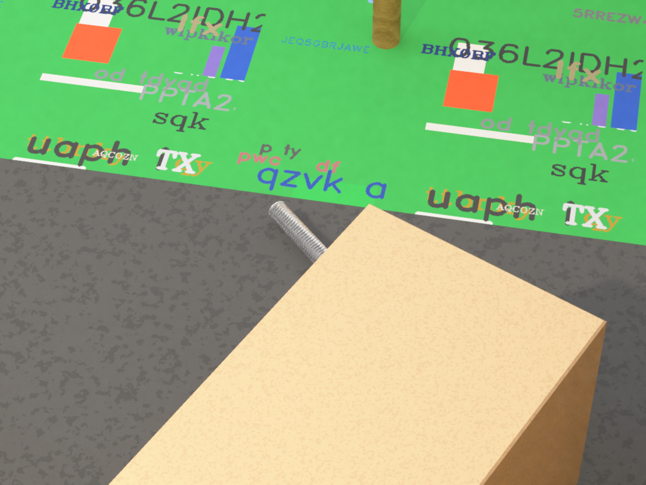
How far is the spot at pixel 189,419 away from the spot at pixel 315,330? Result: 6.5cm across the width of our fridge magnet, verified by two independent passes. ~5cm
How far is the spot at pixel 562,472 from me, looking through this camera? ~57.9cm
